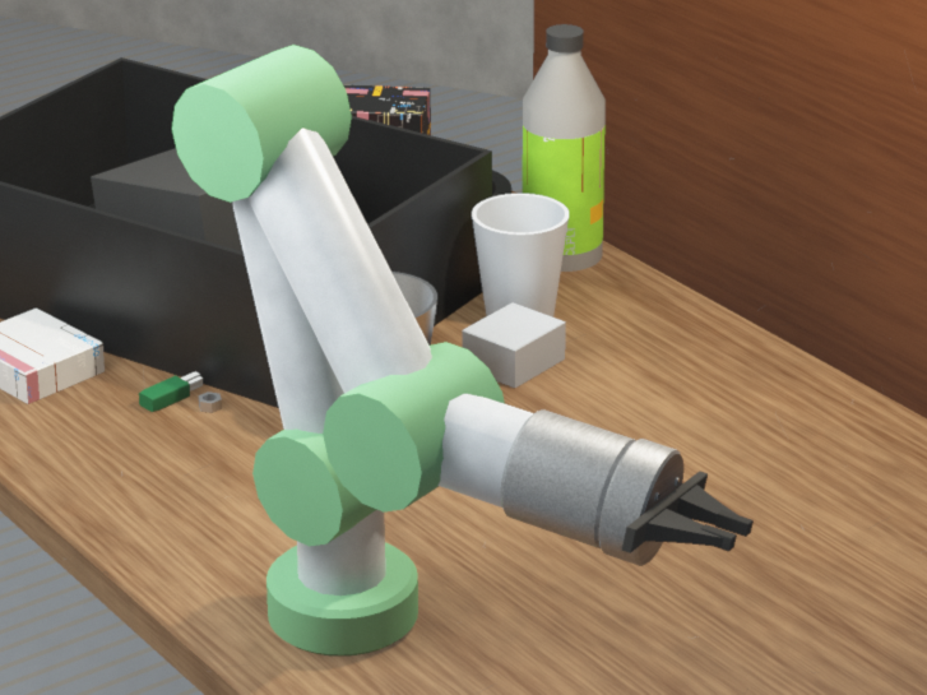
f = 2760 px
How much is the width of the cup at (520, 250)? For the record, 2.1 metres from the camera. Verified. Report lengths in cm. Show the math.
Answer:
Depth = 210.0 cm (your figure)
Endpoints: (479, 254), (562, 256)
Apparent size = √((562 − 479)² + (256 − 254)²) = 83 px
Actual size = depth × apparent size ÷ focal length = 210.0 × 83 ÷ 2760 = 6.3 cm
